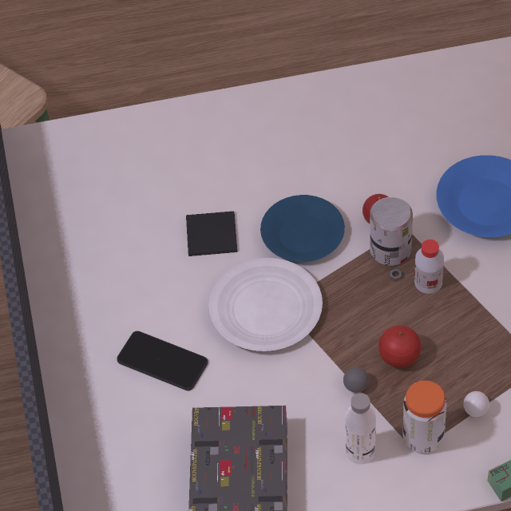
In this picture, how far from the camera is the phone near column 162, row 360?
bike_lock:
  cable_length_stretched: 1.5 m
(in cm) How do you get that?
Real size ~ 14.4 cm
Opposite edges: (125, 345), (200, 375)
Size in the image = sqrt((200 - 125)**2 + (375 - 345)**2) = 81 px
Focal length ~ 1770 px
Depth = focal length * real size / size in the image = 1770 * 14.4 / 81 = 314.7 cm
